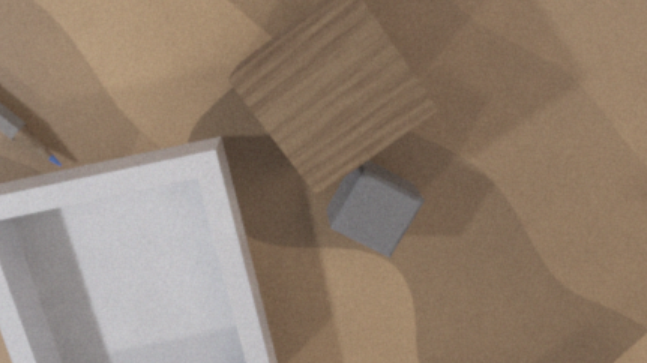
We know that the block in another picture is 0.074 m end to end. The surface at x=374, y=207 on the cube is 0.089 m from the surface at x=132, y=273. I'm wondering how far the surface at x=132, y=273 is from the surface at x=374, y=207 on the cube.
0.089 m

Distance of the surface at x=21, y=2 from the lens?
0.199 m

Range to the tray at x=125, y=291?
0.225 m

